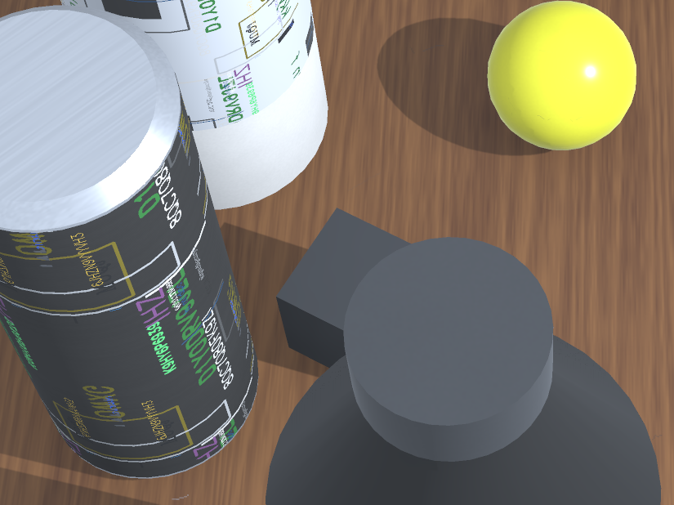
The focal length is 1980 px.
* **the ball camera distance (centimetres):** 51
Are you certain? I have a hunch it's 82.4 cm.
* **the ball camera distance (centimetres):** 51
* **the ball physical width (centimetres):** 3.9
